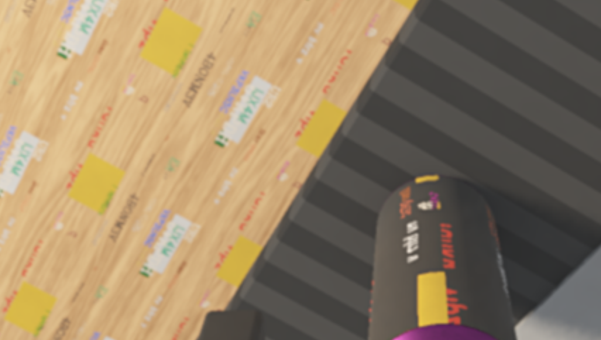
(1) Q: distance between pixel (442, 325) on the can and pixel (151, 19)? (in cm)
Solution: around 108.3 cm
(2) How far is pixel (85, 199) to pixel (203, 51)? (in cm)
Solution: around 30 cm
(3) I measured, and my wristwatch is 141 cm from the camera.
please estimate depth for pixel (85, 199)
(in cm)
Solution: around 143.8 cm
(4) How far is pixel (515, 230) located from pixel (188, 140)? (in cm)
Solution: around 99.4 cm
